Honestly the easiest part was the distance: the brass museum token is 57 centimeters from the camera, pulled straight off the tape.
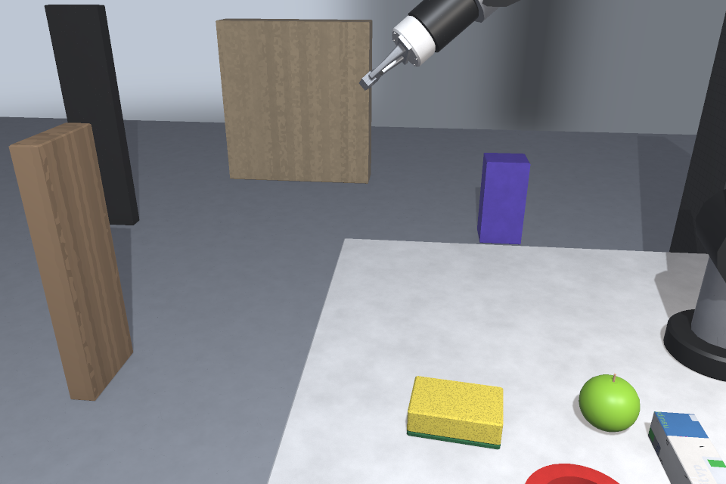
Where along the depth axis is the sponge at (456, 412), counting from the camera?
Approximately 67.3 centimeters.
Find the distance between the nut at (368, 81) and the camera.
Approximately 80.9 centimeters.
